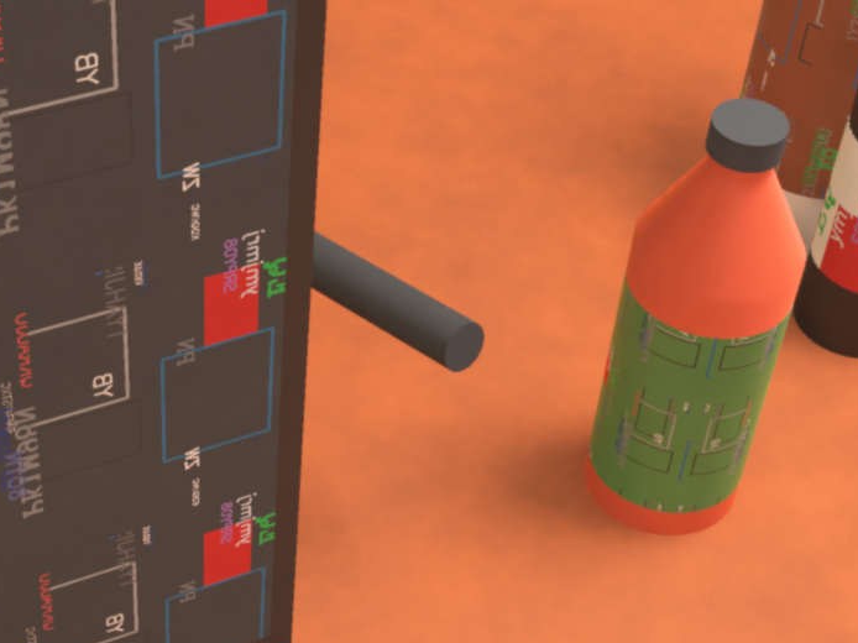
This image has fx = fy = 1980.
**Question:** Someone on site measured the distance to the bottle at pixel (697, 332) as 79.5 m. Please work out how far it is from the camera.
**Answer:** That 79.5 m doesn't fit this picture. I'd estimate 79.5 cm.

